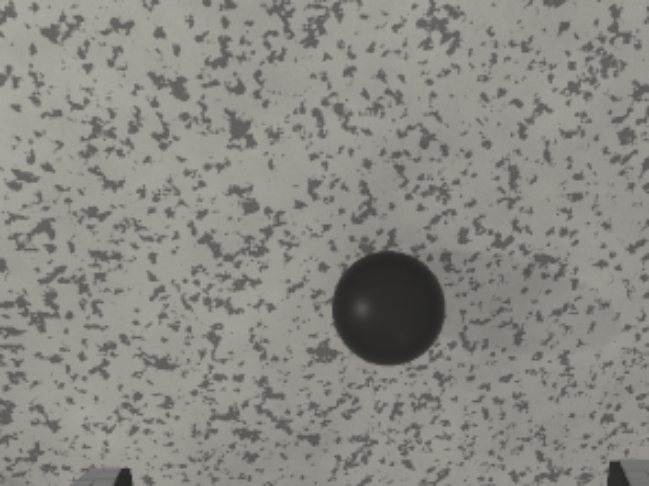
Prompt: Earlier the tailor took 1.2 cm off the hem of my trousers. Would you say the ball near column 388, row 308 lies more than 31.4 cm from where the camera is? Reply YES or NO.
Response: NO.

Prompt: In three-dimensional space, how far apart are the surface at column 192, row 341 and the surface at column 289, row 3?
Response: About 11.2 cm.

